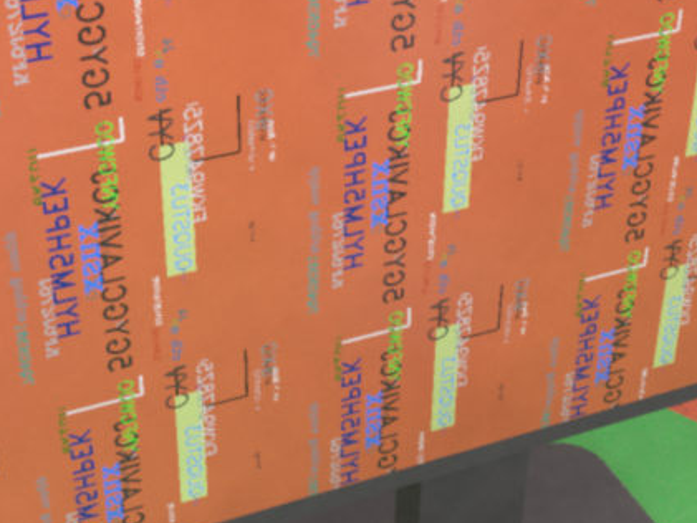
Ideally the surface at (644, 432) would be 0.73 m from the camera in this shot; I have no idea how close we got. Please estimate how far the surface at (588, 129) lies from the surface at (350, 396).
Approximately 0.14 m.
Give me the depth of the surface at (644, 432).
Approximately 0.88 m.
